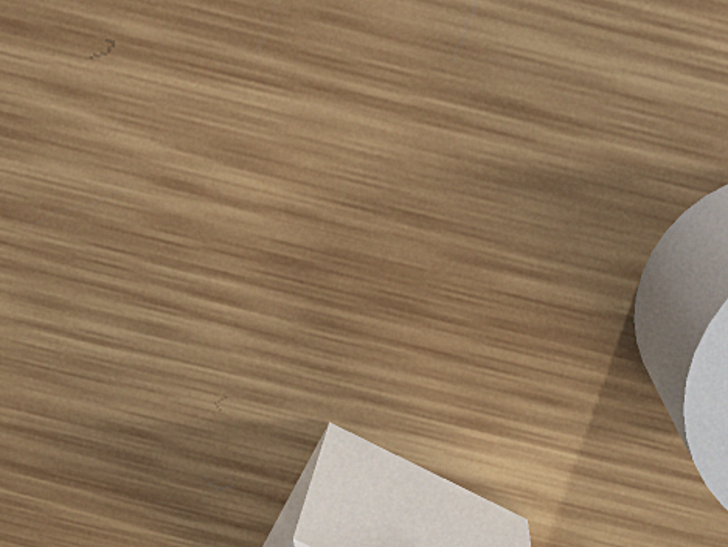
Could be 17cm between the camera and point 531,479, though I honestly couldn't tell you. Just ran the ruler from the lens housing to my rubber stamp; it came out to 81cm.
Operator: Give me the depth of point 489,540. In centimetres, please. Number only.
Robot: 18.9
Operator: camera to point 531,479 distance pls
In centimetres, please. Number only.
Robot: 20.4
